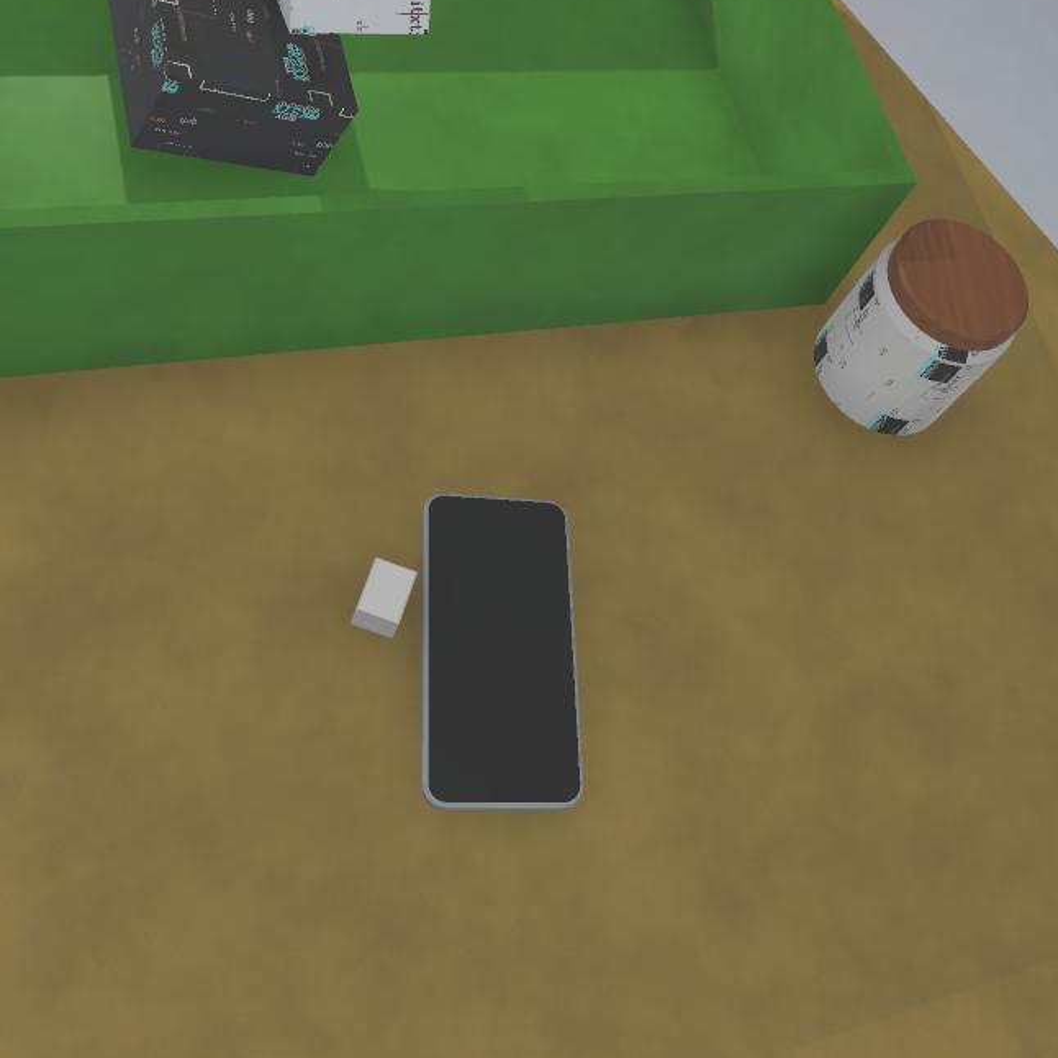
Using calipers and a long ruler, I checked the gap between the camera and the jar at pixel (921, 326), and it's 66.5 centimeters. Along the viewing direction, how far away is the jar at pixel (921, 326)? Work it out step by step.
Depth = 66.5 cm (given)
Answer: 66.5 cm
